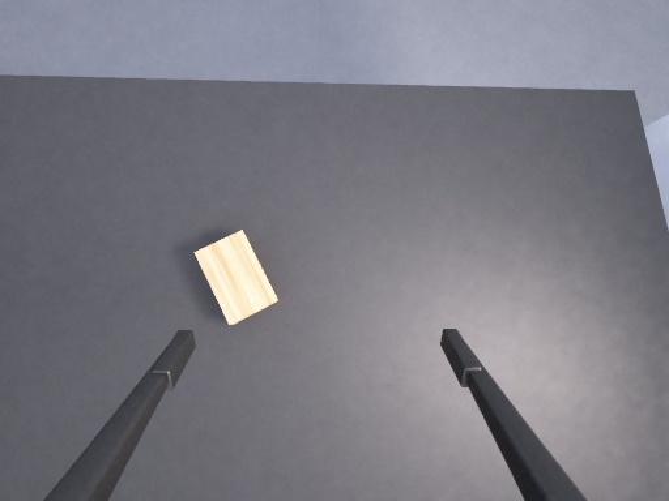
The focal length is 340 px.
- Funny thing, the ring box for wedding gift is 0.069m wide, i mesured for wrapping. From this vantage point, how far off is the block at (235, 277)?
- Maybe 0.247m.
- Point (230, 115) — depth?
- I'd estimate 0.291m.
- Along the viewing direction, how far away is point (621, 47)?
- Its depth is about 1.288m.
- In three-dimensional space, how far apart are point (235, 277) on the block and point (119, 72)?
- Close to 1.118m.
